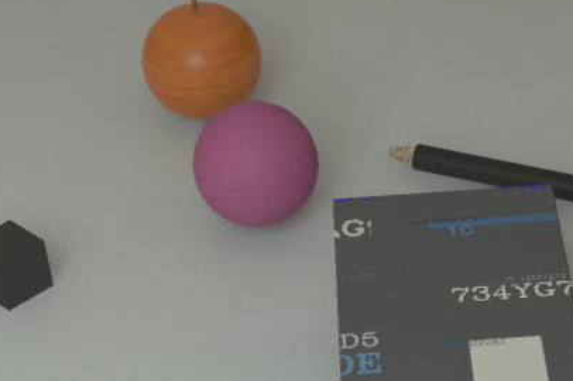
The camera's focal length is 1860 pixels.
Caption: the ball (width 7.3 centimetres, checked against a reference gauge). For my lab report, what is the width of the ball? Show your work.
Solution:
Physical size = 7.3 cm (given)
Answer: 7.3 cm
